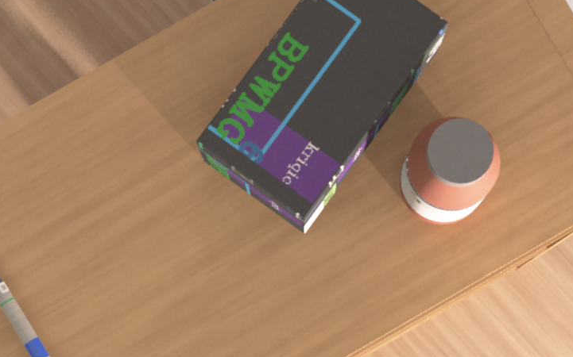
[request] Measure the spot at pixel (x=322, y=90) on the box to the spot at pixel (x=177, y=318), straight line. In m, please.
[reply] 0.15
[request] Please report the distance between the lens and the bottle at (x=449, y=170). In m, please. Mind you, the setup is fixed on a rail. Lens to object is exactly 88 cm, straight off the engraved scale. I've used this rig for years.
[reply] 0.88
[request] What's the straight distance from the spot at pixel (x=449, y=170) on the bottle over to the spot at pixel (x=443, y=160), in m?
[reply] 0.005
